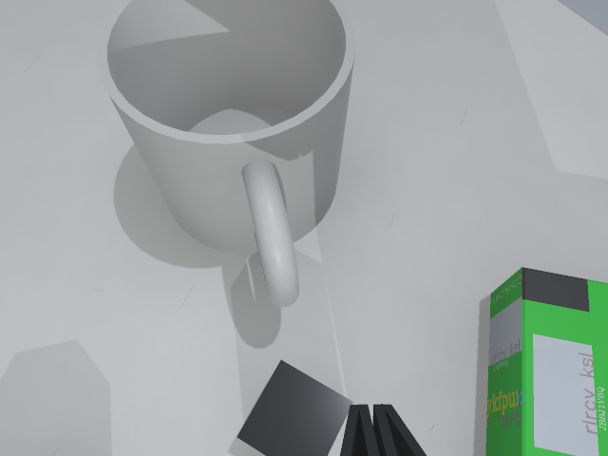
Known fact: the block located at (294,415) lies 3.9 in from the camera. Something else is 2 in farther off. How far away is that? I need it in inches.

5.9 in

